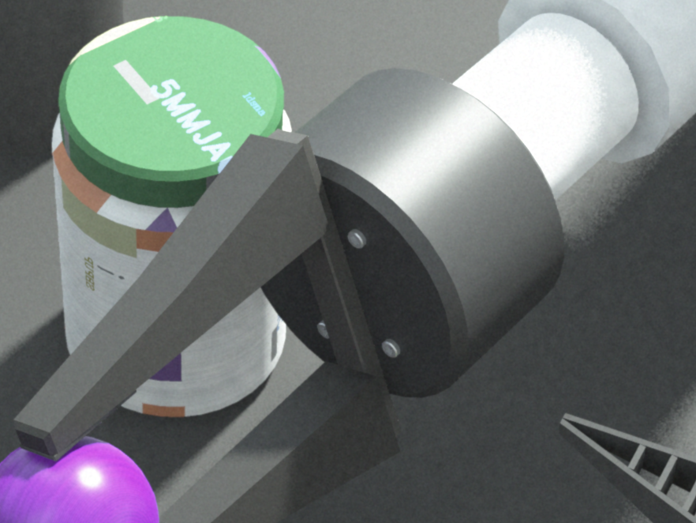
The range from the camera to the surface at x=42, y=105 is 81.8 centimetres.
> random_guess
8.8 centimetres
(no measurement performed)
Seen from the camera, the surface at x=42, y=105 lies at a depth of 81.8 centimetres.
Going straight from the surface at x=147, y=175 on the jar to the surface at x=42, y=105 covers 14.4 centimetres.
